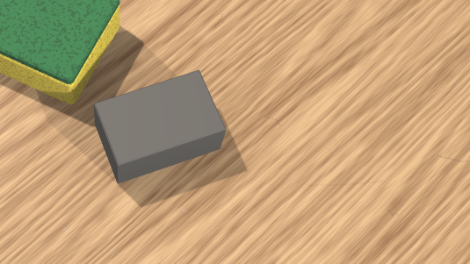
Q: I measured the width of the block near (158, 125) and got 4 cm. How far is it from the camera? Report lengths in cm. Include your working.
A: Physical size ≈ 4.0 cm (from the question)
Edge pixels: (147, 87), (173, 164)
Apparent size = √((173 - 147)² + (164 - 87)²) = 81 px
Focal length ≈ 810 px
Distance from the camera = focal length · physical size / apparent size = 810 · 4.0 / 81 = 40.0 cm
